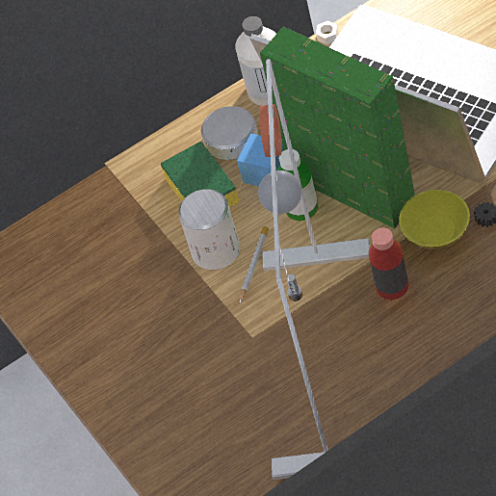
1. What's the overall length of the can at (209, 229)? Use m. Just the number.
0.12
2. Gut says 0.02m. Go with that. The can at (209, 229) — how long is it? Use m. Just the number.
0.12
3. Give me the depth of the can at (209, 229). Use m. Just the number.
3.32
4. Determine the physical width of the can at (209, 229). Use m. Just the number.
0.07
